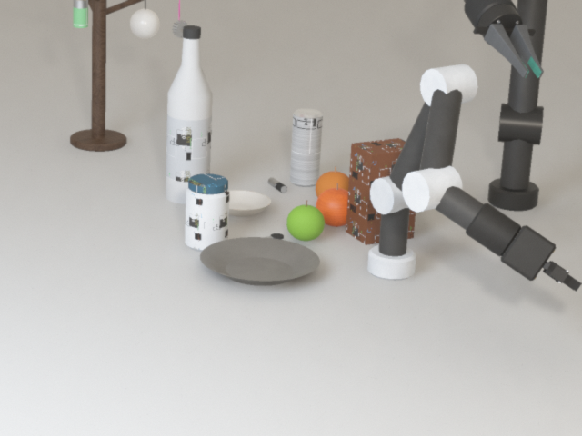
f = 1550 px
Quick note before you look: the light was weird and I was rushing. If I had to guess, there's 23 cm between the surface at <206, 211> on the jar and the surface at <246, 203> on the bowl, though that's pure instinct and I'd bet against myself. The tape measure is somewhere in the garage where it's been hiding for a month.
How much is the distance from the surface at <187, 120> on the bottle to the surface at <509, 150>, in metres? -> About 0.56 m.
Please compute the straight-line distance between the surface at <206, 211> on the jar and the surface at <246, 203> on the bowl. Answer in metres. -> About 0.25 m.
